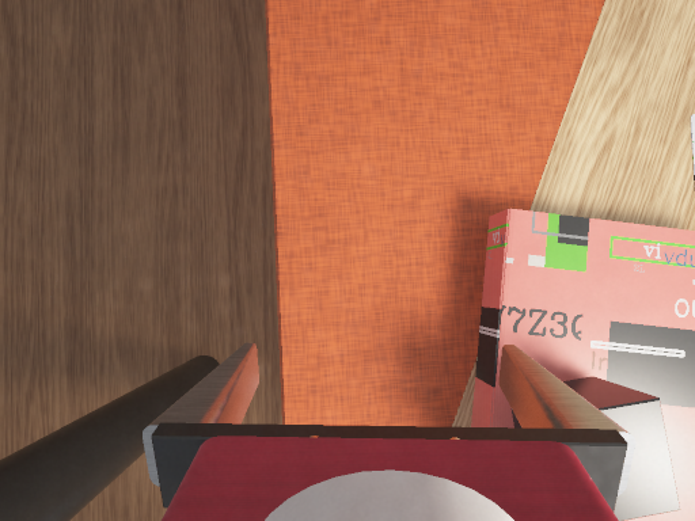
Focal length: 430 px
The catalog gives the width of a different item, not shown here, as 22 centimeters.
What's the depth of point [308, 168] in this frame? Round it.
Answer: 28 centimeters
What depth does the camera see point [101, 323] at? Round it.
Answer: 103 centimeters
